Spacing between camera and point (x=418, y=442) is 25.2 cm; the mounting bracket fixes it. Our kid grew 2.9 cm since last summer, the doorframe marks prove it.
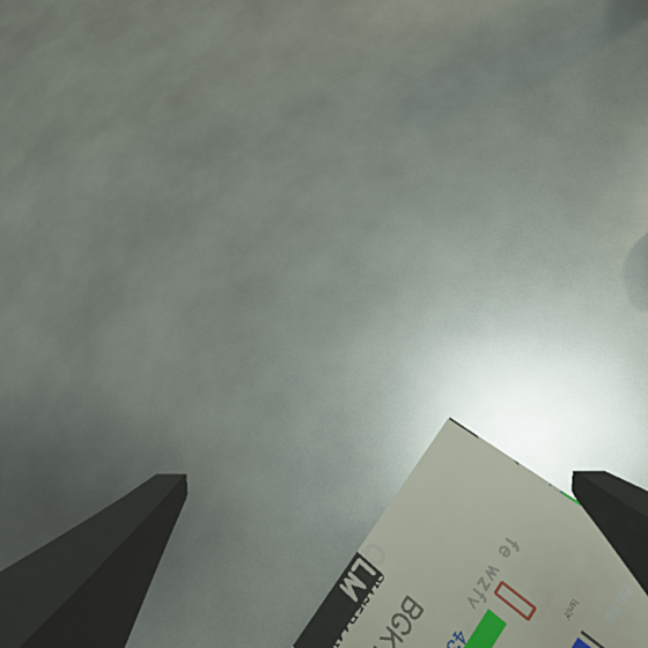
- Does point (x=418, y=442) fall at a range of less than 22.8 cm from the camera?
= no
